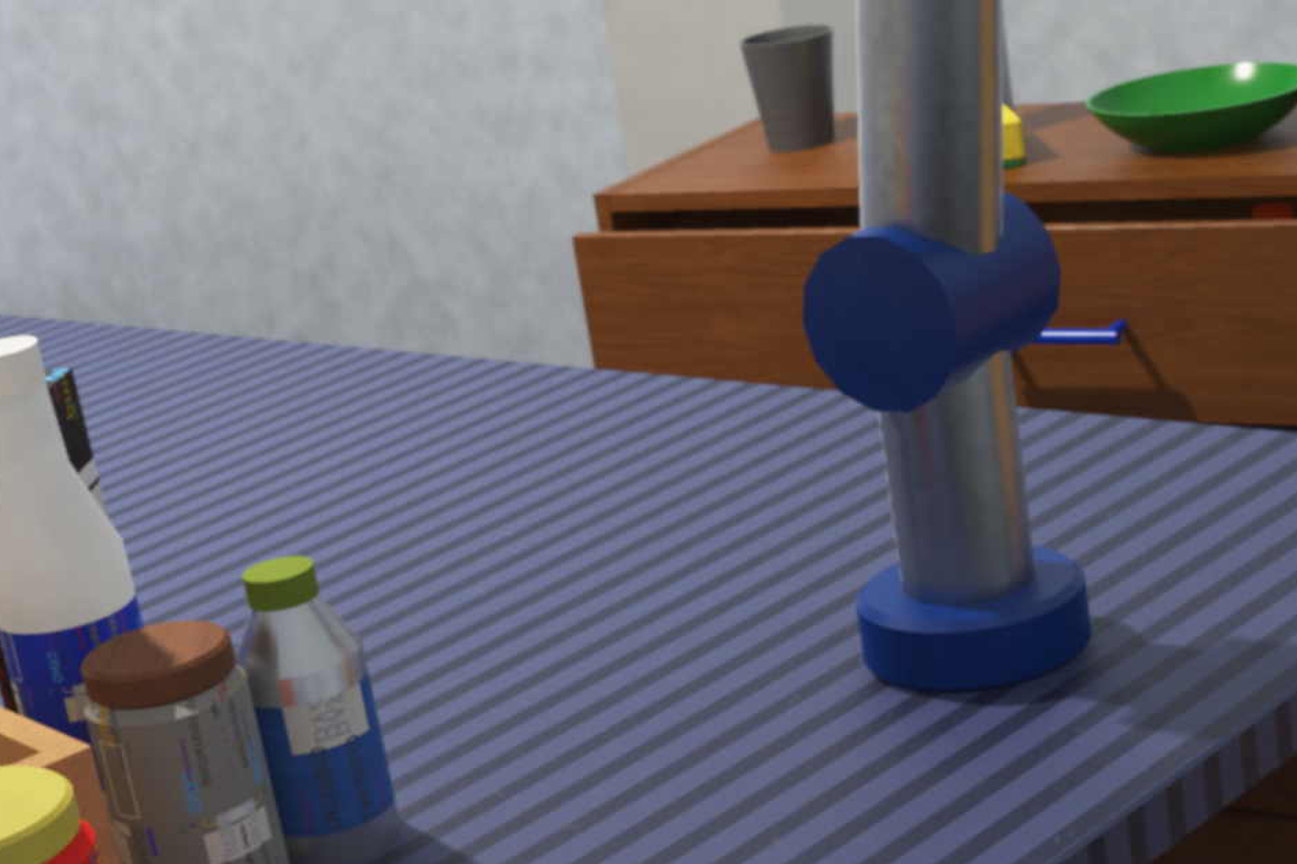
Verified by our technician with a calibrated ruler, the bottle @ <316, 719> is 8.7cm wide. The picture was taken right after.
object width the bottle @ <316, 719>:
8.7cm
